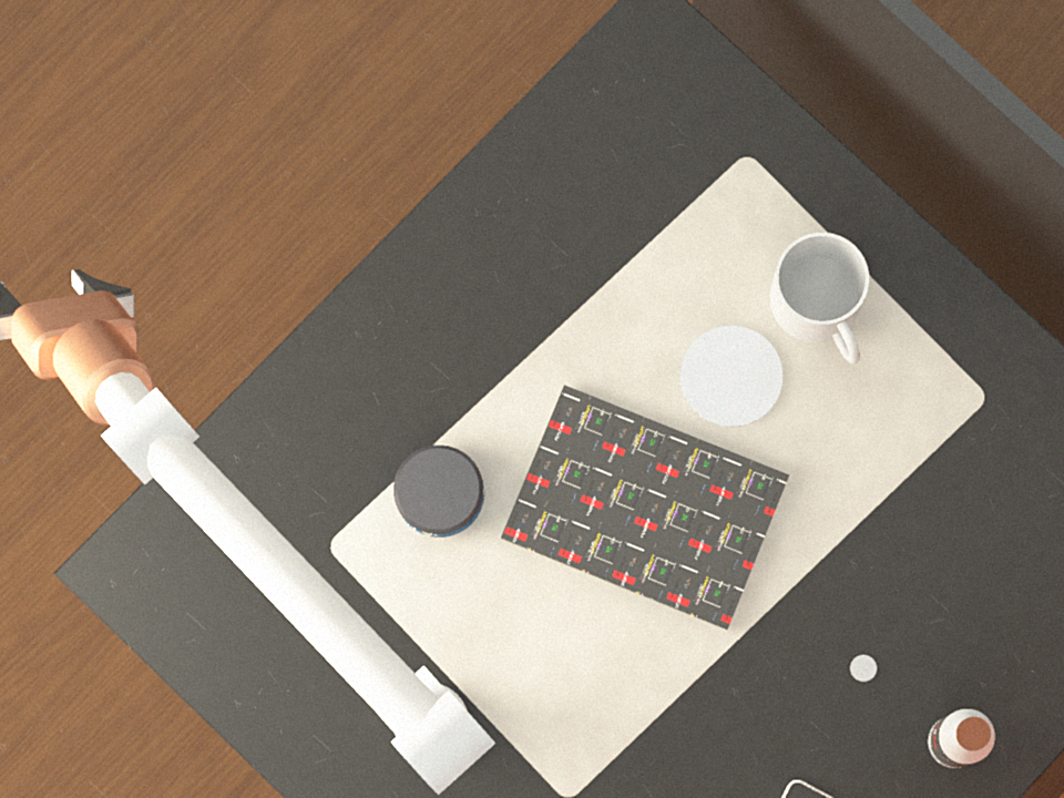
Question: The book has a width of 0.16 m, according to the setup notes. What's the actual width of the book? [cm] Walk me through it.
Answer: True size = 16.0 cm, as given
No estimate is needed, so the answer is 16.0 cm.
